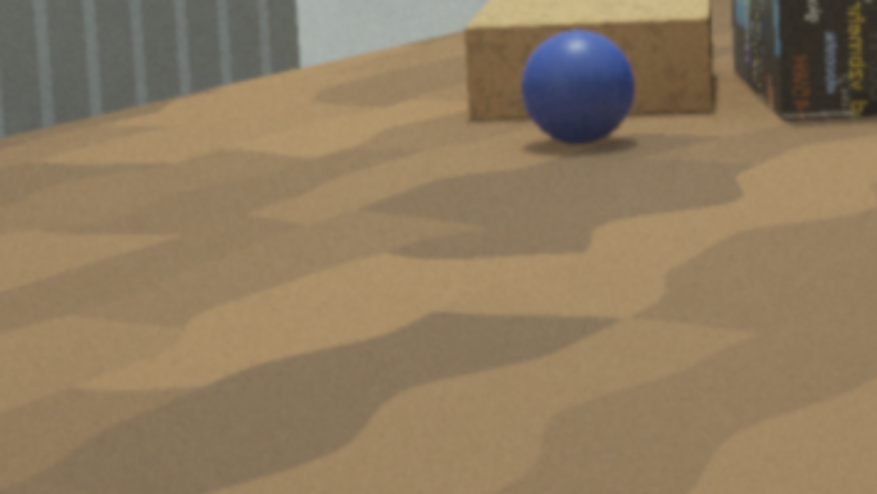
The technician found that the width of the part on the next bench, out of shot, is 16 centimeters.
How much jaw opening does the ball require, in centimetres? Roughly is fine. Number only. 4
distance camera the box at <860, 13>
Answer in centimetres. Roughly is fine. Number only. 83
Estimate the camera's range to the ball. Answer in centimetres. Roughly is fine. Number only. 79
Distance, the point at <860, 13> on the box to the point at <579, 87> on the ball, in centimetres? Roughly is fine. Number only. 11
